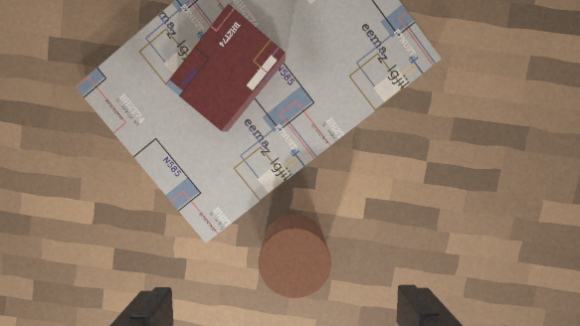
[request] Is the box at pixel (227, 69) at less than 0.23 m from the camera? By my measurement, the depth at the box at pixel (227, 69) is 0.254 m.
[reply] No
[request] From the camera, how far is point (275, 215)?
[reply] 0.312 m
